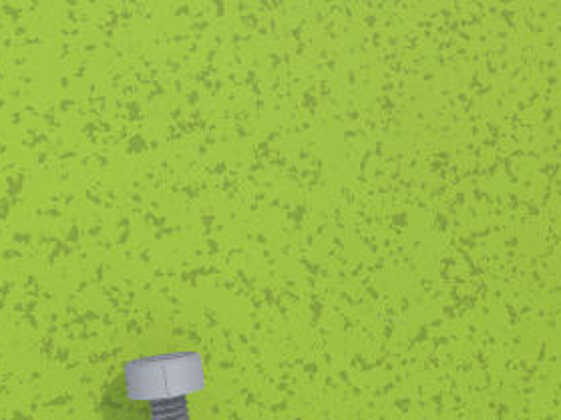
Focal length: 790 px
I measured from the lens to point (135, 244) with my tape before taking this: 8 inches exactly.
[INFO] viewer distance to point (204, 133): 8.4 inches.
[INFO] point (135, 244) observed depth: 8 inches.
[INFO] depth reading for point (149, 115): 8.2 inches.
